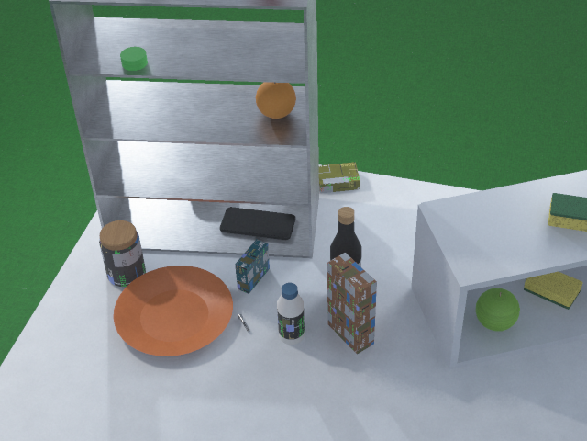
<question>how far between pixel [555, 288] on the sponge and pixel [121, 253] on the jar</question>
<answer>0.84m</answer>
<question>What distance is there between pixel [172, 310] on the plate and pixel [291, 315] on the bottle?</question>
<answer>0.26m</answer>
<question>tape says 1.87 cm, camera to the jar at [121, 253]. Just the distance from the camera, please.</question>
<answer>Roughly 1.87m. The 1.87 cm figure must have the wrong number or unit.</answer>
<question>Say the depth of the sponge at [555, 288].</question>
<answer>1.86m</answer>
